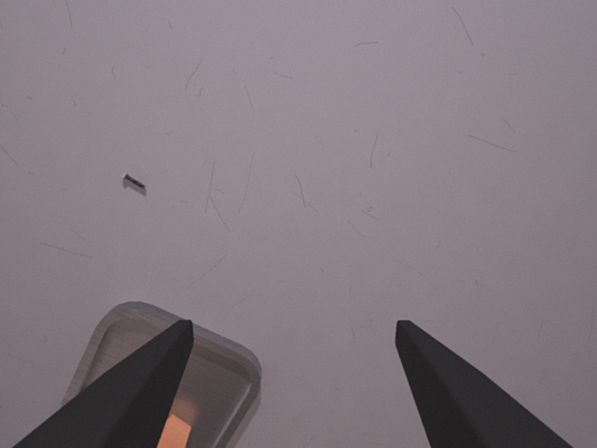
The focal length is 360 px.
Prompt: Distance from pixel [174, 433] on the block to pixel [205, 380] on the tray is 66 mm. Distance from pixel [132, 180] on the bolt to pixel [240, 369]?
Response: Roughly 232 mm.

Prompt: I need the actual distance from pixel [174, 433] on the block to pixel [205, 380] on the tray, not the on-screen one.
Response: 66 mm.

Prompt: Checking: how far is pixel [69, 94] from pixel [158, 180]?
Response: Roughly 105 mm.

